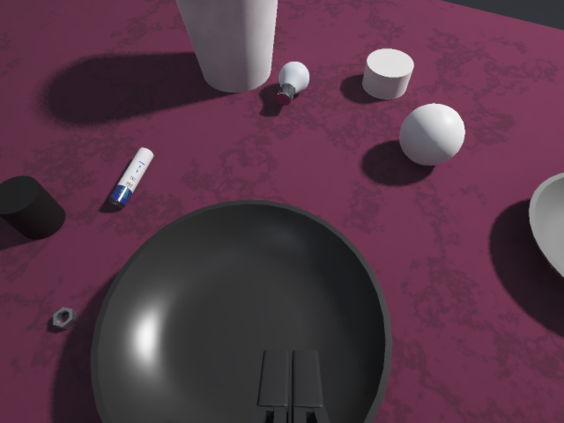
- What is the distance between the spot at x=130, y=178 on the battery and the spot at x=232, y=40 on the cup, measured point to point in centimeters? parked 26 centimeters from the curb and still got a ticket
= 11.7
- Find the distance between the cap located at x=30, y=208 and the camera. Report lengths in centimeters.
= 20
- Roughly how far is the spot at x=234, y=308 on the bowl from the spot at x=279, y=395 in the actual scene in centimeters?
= 8.7
